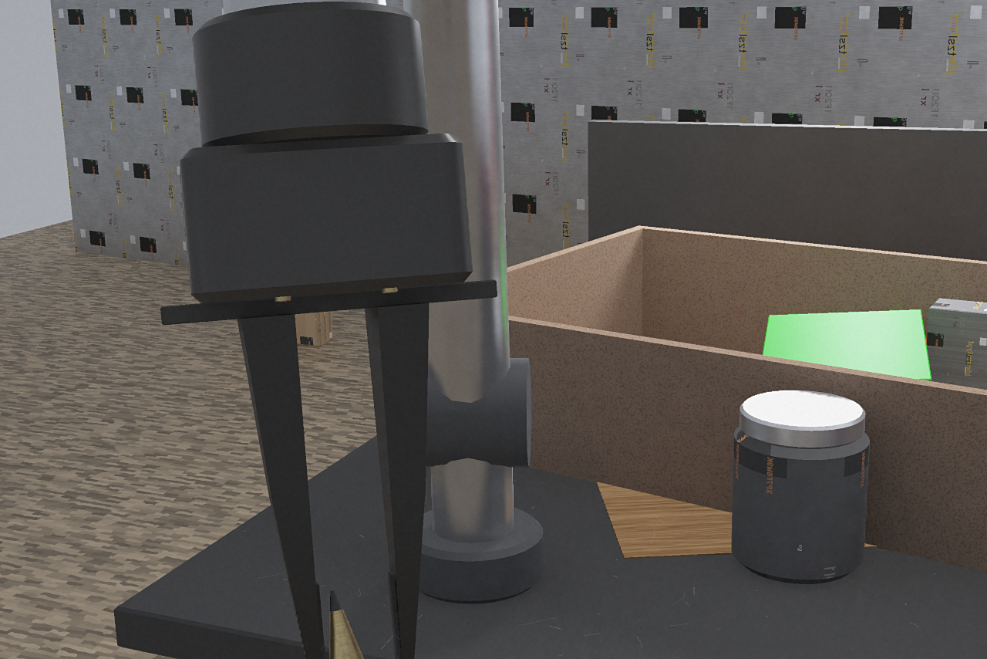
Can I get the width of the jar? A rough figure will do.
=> 0.08 m
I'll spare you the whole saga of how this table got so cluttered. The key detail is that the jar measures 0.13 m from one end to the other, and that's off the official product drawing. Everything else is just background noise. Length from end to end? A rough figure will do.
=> 0.13 m
